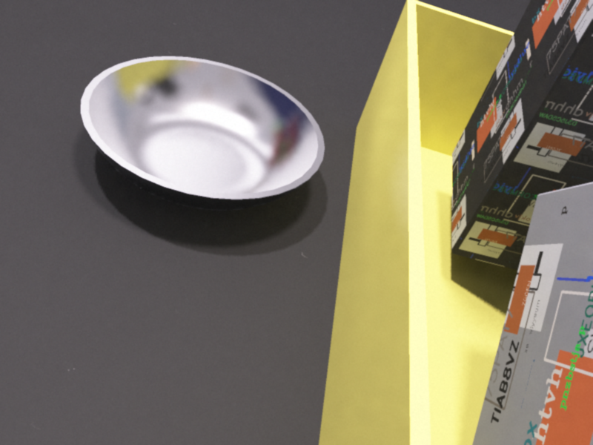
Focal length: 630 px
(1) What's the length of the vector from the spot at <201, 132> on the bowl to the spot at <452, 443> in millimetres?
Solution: 175 millimetres
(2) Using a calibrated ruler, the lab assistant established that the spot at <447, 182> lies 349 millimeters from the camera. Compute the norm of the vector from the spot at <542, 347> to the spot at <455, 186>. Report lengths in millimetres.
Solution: 132 millimetres
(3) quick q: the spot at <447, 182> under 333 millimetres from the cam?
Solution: no
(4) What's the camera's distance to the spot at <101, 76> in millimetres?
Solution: 290 millimetres
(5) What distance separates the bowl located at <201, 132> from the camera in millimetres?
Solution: 319 millimetres
